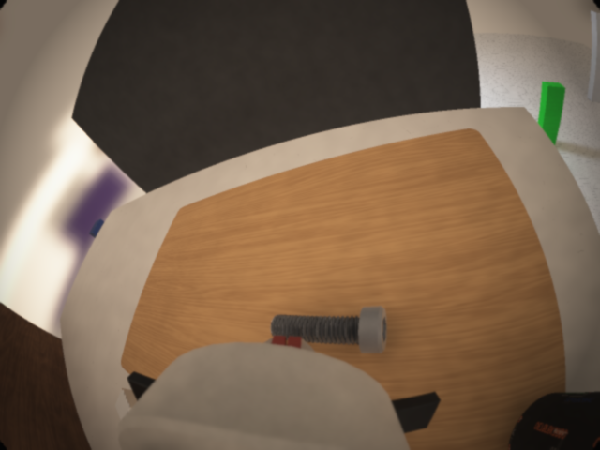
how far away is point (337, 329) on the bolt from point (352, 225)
0.1 m
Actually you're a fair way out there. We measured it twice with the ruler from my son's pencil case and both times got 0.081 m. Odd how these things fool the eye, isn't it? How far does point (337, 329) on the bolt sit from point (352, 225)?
0.081 m
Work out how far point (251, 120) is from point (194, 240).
0.358 m
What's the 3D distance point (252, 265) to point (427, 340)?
0.144 m
